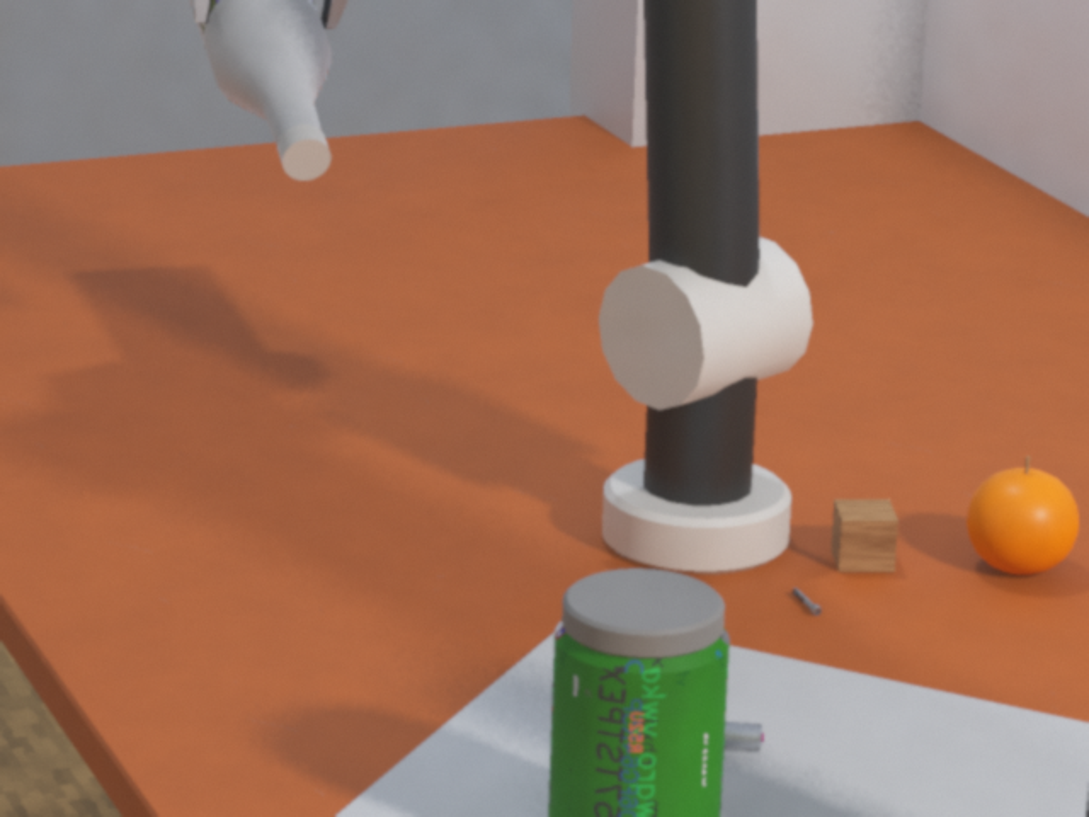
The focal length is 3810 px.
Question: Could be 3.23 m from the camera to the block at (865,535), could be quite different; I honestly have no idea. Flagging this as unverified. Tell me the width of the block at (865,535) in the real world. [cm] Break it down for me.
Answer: Distance from the camera ≈ 221.6 cm
Edges: (832, 535), (895, 535)
Size in pixels = 895 - 832 = 63 px
Physical size = distance from the camera · size in pixels / focal length = 221.6 · 63 / 3810 = 3.7 cm
